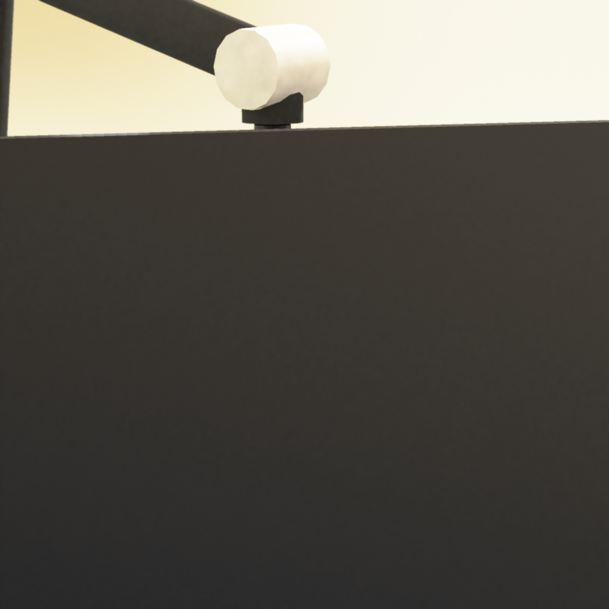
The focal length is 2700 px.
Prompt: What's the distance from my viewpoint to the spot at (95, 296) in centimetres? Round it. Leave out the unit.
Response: 315

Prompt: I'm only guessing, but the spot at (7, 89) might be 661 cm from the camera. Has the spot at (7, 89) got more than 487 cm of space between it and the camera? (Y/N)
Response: N

